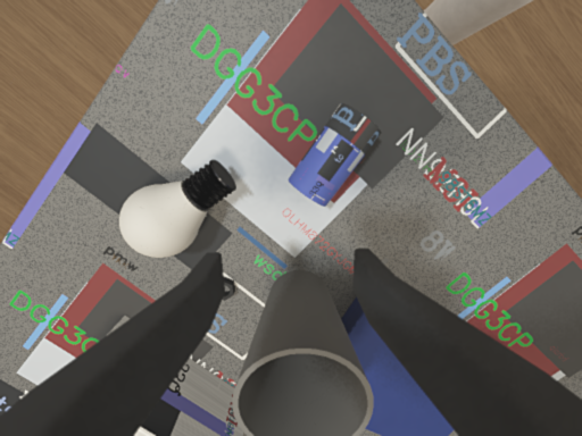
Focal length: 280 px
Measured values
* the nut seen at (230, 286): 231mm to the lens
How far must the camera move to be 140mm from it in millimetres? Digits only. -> 91
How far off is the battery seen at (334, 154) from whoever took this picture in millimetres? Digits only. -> 176
